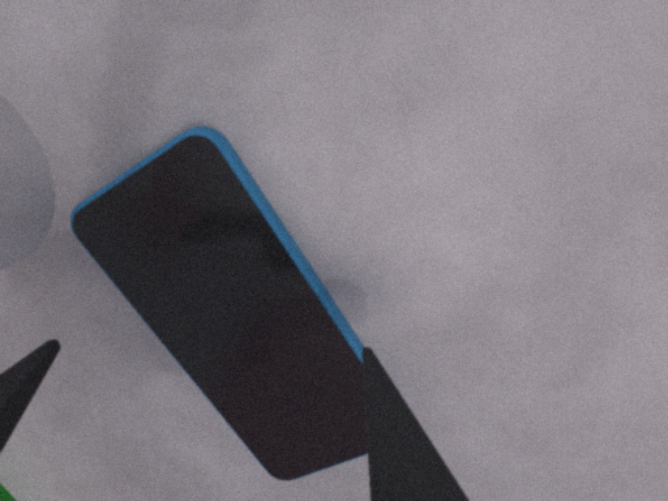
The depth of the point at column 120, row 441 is 223 mm.
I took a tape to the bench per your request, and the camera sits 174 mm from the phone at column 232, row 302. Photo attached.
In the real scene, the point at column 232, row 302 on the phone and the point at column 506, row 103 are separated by 117 mm, point to point.
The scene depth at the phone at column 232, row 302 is 174 mm.
